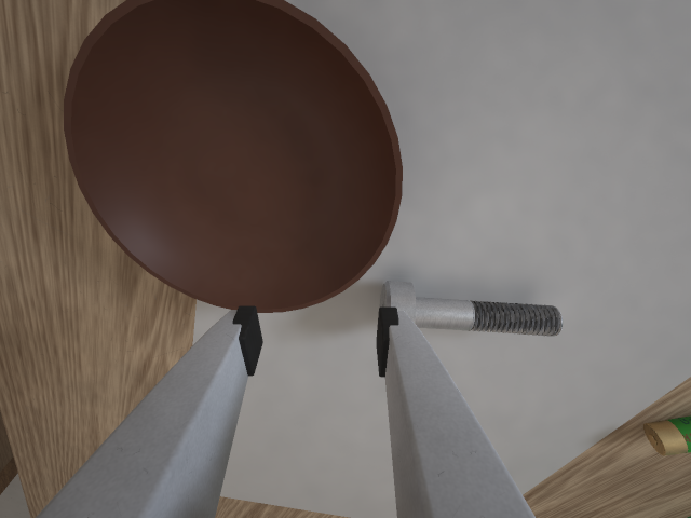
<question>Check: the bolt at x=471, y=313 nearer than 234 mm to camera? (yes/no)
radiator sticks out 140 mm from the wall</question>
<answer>Yes.</answer>
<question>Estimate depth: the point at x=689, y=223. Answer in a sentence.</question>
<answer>The z-distance from the camera to the point at x=689, y=223 is 190 mm.</answer>
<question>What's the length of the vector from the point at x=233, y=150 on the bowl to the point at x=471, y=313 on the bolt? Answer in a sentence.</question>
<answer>From the point at x=233, y=150 on the bowl to the point at x=471, y=313 on the bolt it is 166 mm.</answer>
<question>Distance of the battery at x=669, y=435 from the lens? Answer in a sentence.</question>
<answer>The battery at x=669, y=435 has a depth from the camera of 279 mm.</answer>
